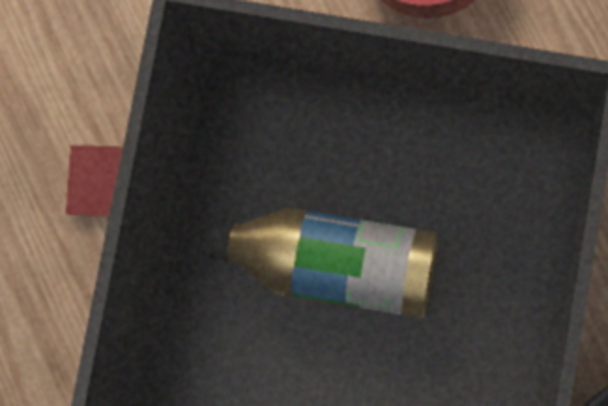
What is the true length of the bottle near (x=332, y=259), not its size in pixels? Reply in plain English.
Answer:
Around 157 millimeters, longest side.
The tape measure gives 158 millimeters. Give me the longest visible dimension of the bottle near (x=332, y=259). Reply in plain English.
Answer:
158 millimeters end to end.
